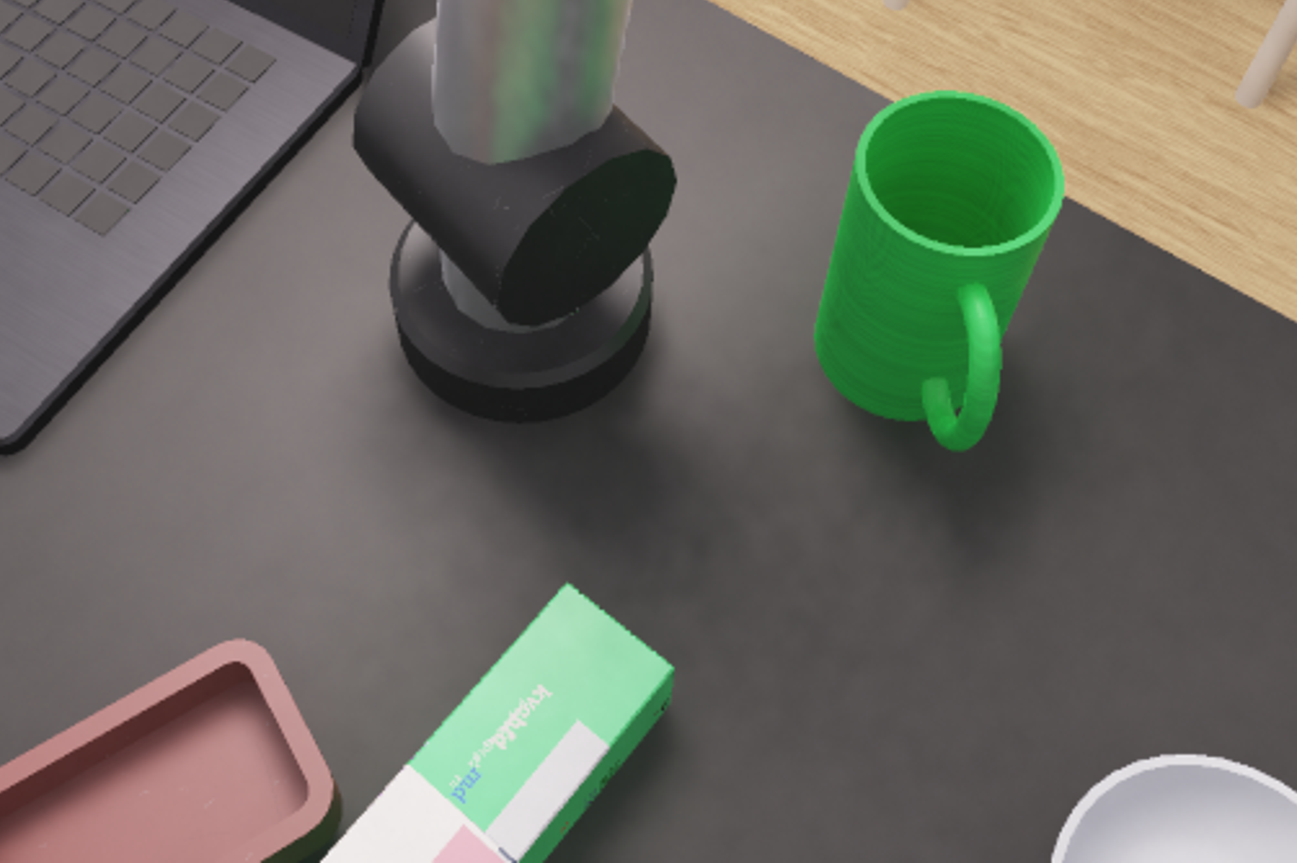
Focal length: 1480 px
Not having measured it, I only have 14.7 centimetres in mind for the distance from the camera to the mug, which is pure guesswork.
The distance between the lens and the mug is 49.2 centimetres.
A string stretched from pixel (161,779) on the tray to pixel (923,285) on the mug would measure 29.9 centimetres.
